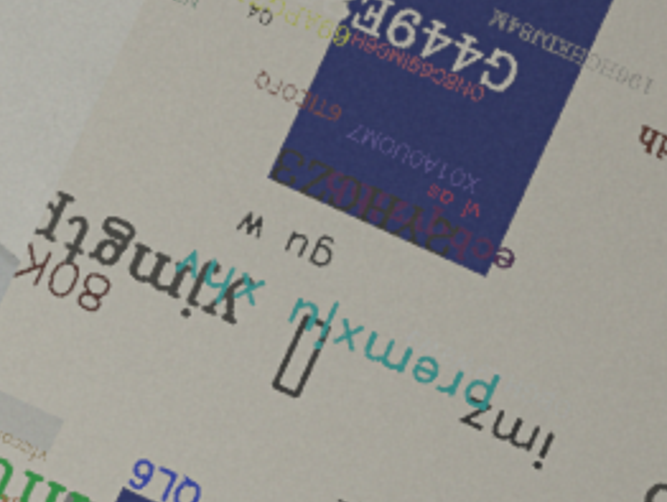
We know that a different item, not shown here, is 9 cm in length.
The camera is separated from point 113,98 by 60 cm.
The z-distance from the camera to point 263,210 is 60 cm.
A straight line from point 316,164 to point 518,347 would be 5 cm long.
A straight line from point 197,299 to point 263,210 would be 2 cm long.
